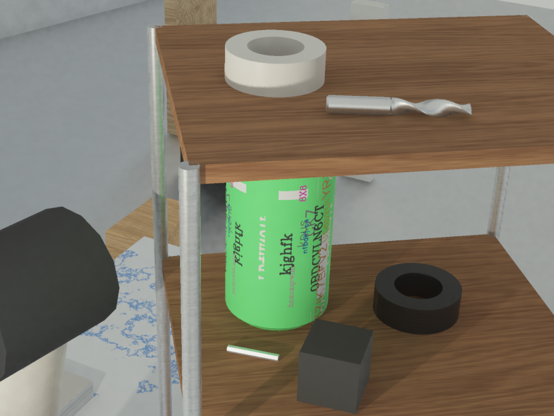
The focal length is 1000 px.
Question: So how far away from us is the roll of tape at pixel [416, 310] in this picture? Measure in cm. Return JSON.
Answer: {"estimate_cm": 63.6}

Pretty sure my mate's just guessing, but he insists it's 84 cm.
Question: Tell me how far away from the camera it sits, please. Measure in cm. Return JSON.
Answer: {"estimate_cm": 63.6}

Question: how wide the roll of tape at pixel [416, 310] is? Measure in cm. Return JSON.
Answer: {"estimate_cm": 5.6}

